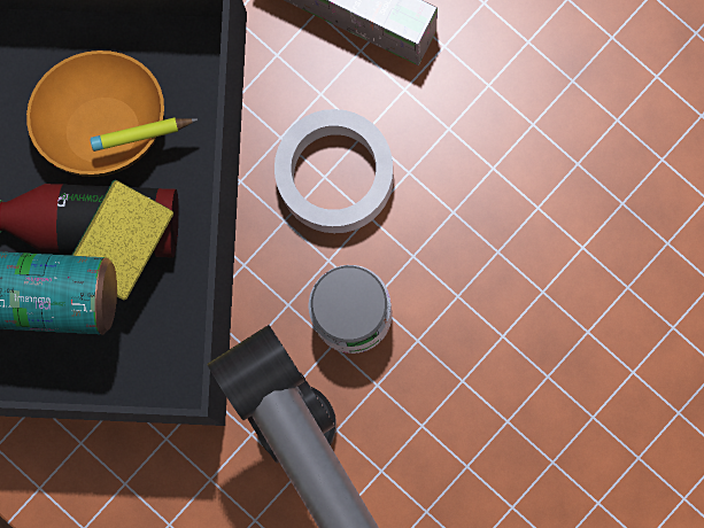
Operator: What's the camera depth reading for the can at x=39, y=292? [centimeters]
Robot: Approx. 194 cm
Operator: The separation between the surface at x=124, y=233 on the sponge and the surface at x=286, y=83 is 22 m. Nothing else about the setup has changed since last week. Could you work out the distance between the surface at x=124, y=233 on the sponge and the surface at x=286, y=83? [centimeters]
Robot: That 22 m doesn't fit this picture. I'd estimate 22 cm.
